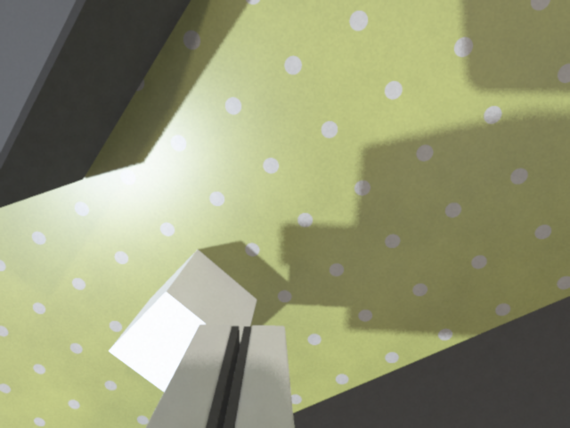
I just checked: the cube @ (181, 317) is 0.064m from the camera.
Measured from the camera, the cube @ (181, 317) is 0.064m away.
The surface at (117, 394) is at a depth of 0.097m.
